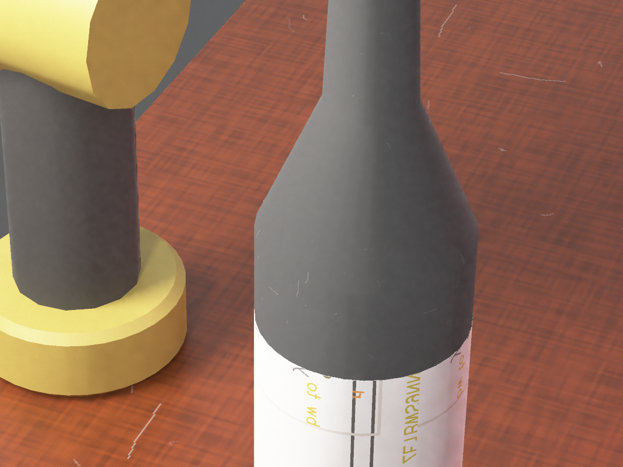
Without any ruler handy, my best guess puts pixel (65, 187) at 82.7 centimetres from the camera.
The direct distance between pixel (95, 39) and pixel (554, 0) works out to 46 centimetres.
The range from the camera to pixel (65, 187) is 91.9 centimetres.
